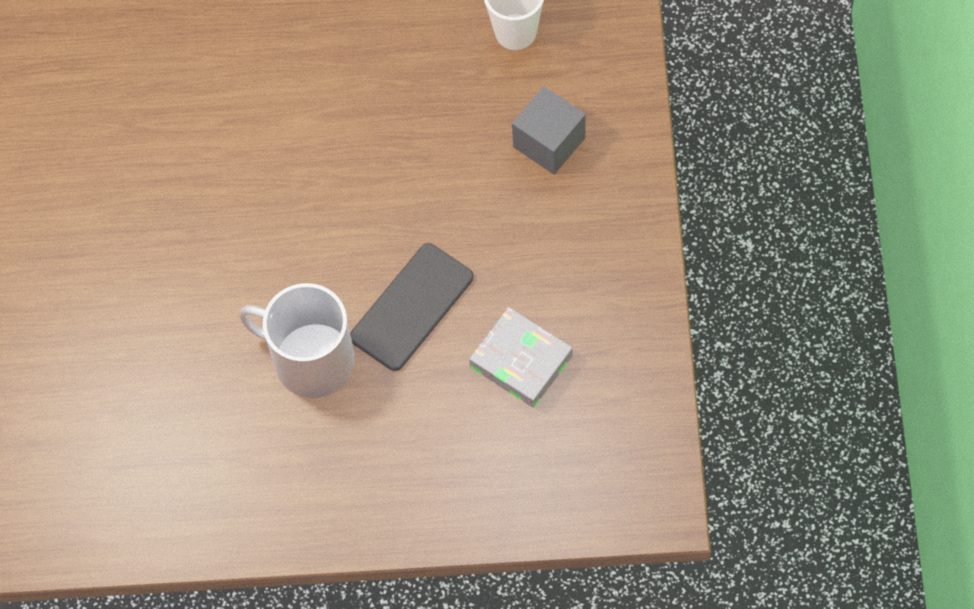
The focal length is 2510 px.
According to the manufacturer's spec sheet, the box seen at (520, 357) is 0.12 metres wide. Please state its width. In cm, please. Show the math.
Real size = 12.0 cm (given)
Answer: 12.0 cm
